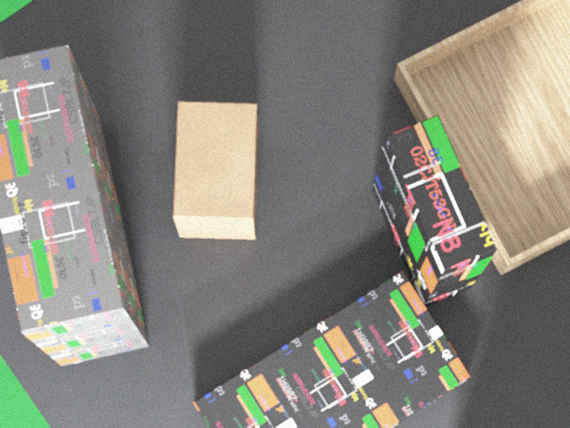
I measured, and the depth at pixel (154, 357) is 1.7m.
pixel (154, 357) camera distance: 1.7m
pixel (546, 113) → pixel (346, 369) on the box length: 0.3m
